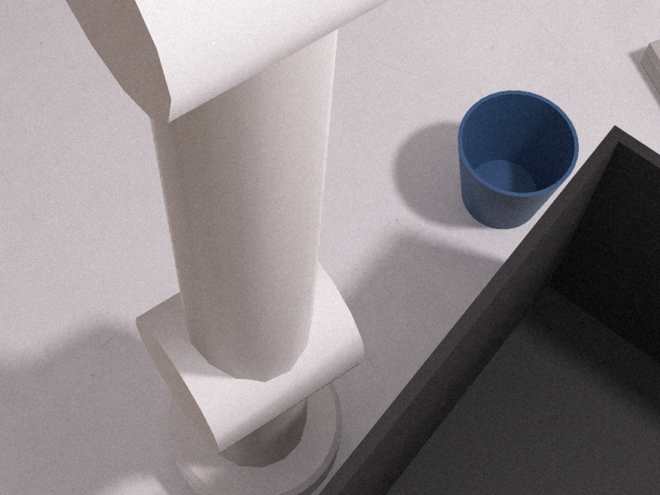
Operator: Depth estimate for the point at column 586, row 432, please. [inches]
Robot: The camera is 35.3 inches from the point at column 586, row 432.
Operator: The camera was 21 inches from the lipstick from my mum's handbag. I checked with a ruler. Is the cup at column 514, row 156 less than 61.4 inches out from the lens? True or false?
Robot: true
